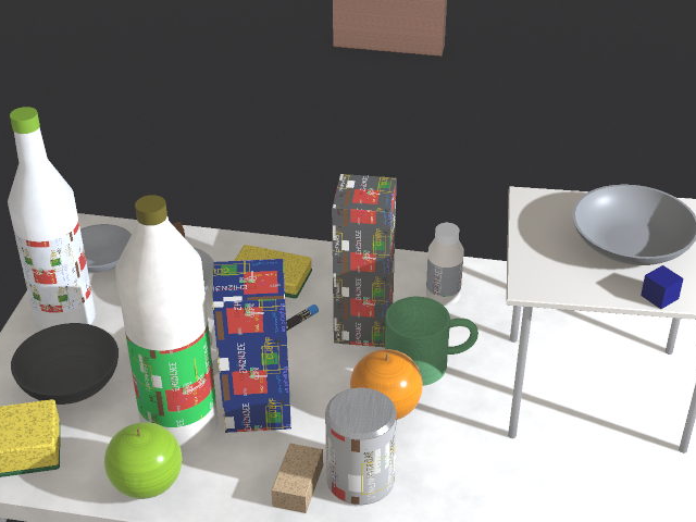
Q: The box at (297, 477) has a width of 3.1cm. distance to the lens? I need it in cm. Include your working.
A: Real span = 3.1 cm, as given
Opposite edges: (279, 471), (316, 484)
Apparent span = √((316 - 279)² + (484 - 471)²) = 39 px
Focal length ≈ 1150 px
Distance = focal length · real span / apparent span = 1150 · 3.1 / 39 = 91.4 cm
